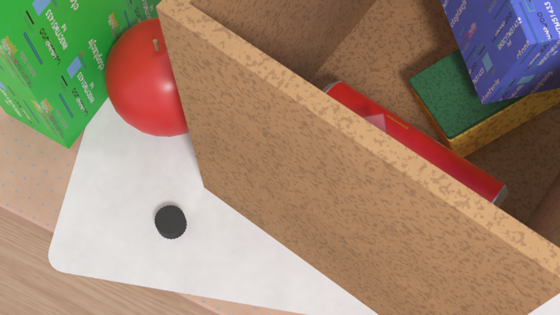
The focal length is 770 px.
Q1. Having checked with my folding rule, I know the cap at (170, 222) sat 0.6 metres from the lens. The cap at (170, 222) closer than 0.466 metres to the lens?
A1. no

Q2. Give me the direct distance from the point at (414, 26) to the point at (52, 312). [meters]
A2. 1.289

